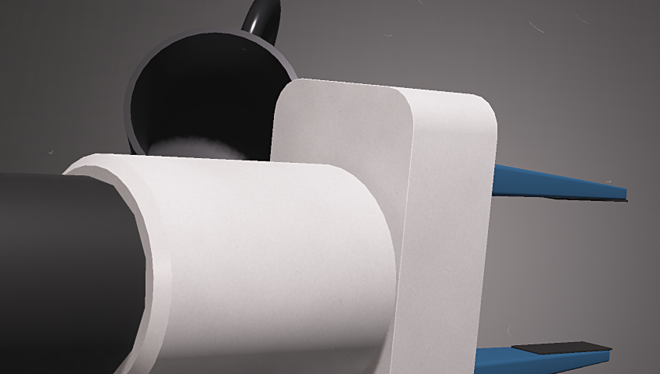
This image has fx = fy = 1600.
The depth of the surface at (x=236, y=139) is 77.3 cm.
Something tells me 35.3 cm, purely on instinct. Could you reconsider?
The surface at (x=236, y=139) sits 77.3 cm from the camera.
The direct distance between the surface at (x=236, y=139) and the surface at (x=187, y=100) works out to 3 cm.
